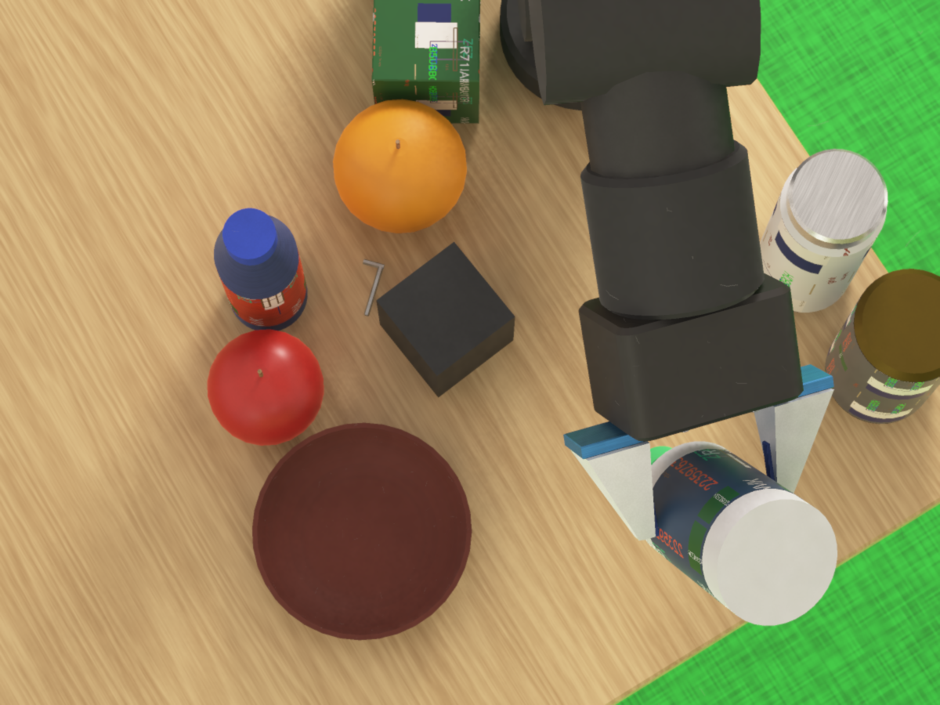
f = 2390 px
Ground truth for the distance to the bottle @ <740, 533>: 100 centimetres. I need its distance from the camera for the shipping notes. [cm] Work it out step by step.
Distance from the camera ~ 100.0 cm (given)
Answer: 100.0 cm
